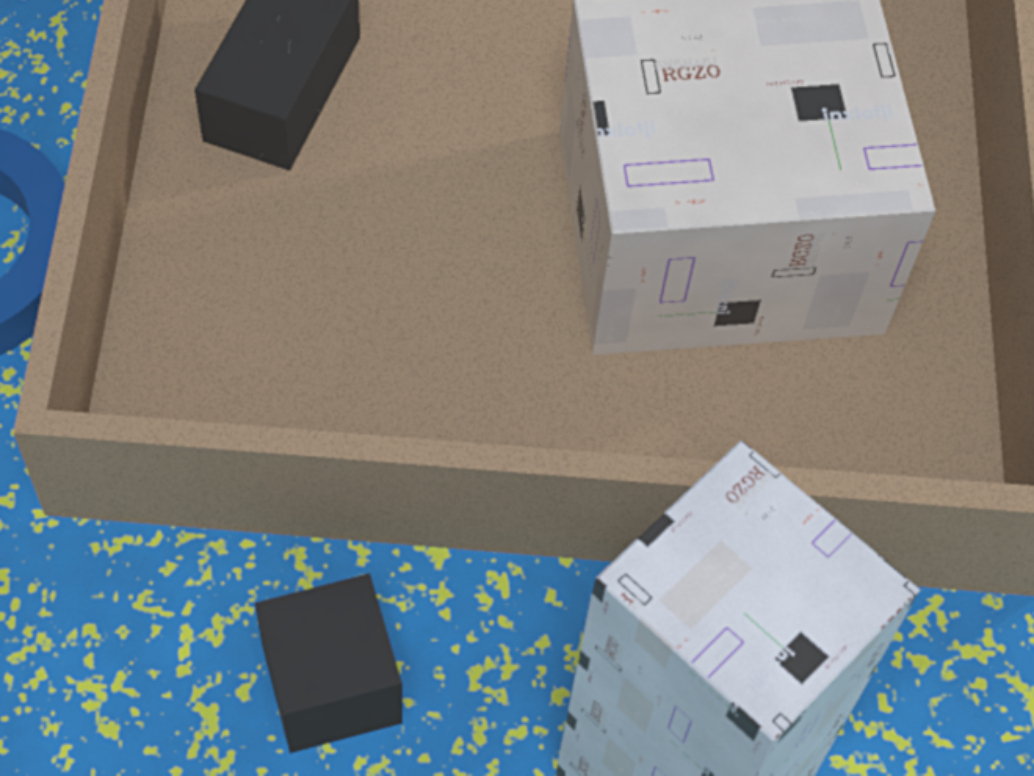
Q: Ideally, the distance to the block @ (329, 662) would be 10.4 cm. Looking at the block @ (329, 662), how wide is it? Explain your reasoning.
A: Distance ≈ 72.8 cm
Opposite edges: (270, 678), (391, 647)
Apparent span = √((391 − 270)² + (678 − 647)²) = 125 px
Focal length ≈ 1970 px
True span = distance × apparent span / focal length = 72.8 × 125 / 1970 = 4.6 cm
